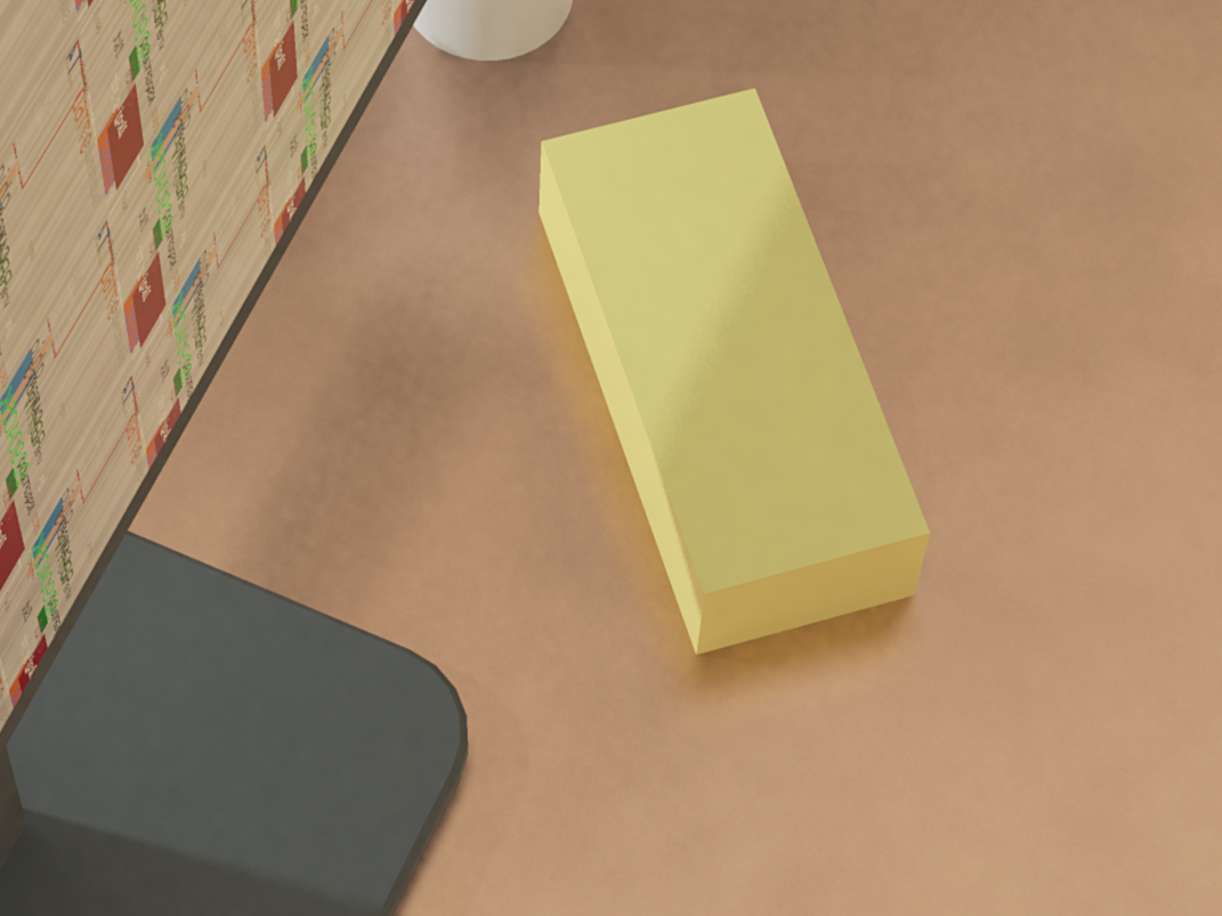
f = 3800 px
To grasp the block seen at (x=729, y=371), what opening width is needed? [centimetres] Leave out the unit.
6.6
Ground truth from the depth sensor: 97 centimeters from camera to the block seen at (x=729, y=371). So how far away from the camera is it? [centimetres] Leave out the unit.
97
